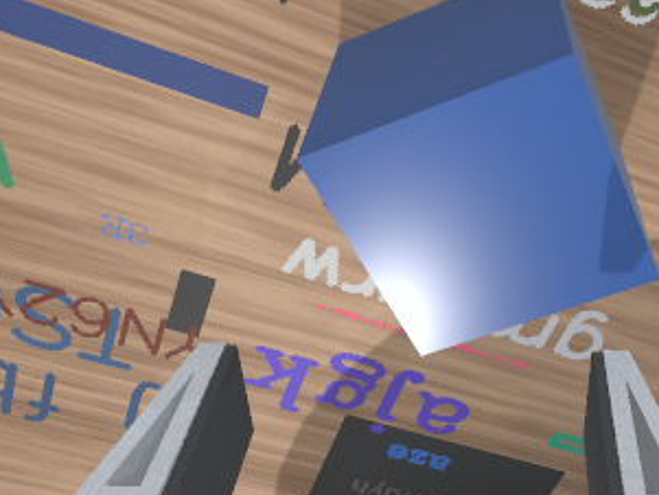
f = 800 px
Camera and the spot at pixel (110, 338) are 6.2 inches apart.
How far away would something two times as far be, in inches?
12.4
